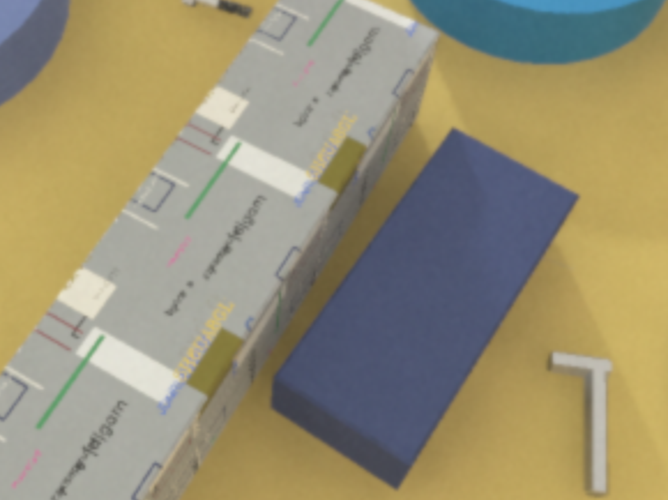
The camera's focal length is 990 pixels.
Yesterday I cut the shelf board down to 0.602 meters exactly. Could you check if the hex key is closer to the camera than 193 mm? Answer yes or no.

no

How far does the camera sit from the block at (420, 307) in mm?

247 mm

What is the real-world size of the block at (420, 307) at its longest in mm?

91 mm

